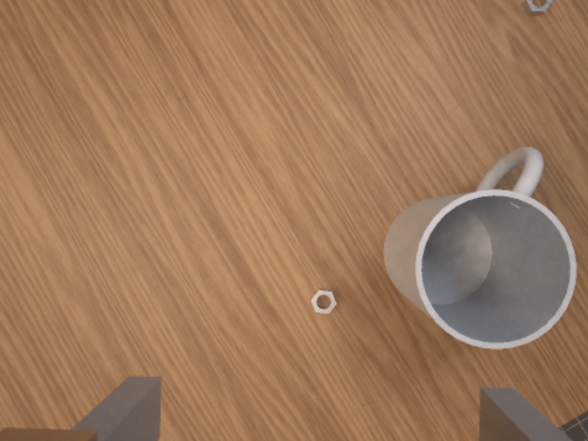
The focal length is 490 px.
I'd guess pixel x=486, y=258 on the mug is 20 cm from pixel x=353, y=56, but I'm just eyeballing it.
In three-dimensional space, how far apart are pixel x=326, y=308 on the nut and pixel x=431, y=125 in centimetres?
approximately 15 cm
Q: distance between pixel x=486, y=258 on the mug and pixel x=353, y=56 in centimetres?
approximately 18 cm
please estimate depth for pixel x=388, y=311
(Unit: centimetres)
approximately 36 cm
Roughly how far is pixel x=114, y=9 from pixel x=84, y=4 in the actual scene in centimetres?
approximately 2 cm
